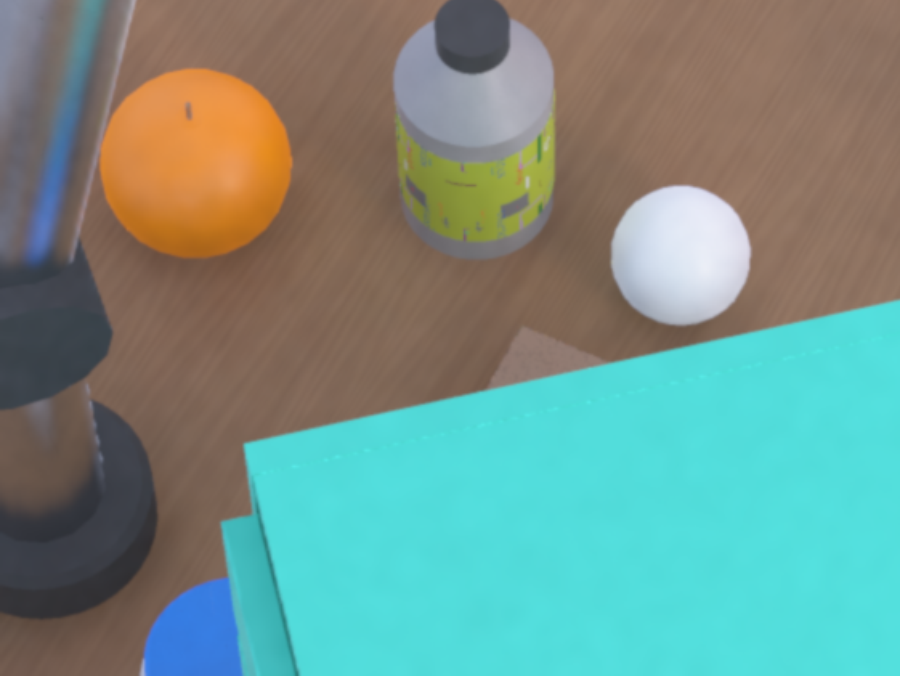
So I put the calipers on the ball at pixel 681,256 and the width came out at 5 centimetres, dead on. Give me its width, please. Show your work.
Real size ≈ 5.0 cm (given)
So the width is 5.0 cm.
